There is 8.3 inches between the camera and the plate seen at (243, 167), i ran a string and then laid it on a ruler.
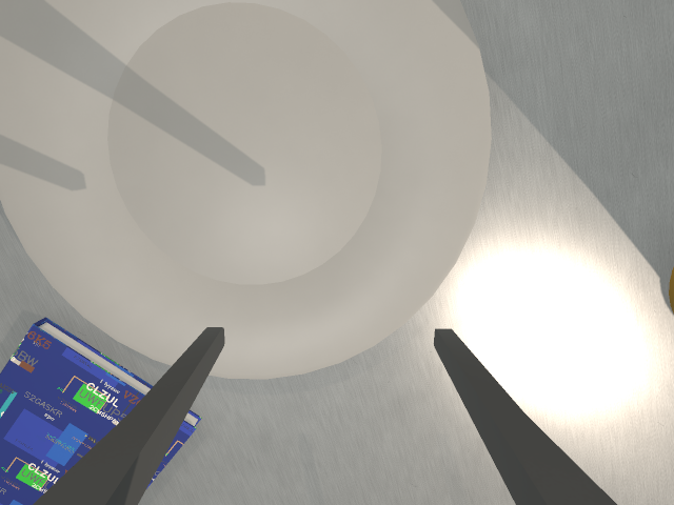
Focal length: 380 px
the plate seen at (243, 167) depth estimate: 8.3 inches
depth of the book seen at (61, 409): 9.3 inches
